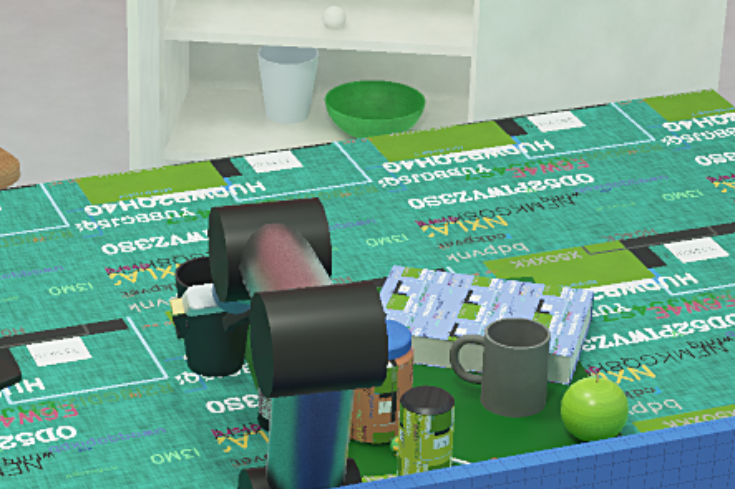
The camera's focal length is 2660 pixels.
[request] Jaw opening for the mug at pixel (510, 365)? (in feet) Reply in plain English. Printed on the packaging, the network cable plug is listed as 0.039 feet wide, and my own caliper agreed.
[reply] Something like 0.3 feet.
